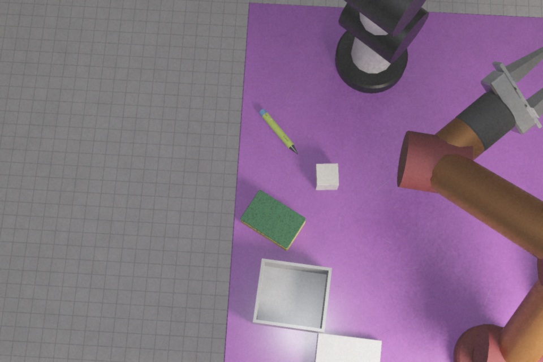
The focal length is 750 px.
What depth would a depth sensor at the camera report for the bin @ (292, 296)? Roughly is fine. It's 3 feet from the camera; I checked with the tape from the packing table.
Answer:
No need to estimate: it's 3 feet.
